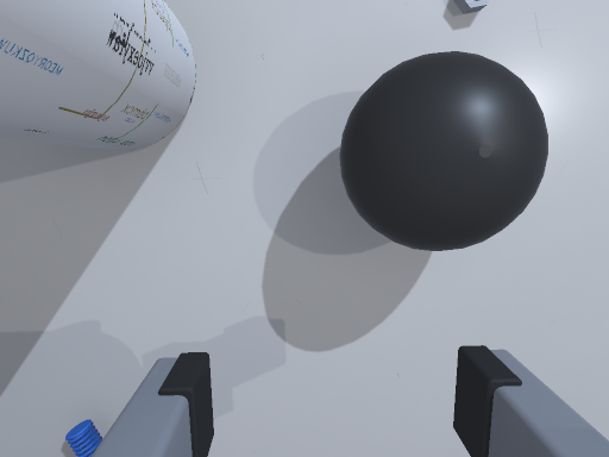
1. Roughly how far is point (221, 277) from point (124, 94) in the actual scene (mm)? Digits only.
94
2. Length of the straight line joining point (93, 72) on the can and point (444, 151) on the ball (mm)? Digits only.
90
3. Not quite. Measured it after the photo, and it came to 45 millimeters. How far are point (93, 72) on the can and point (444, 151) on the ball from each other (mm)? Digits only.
45
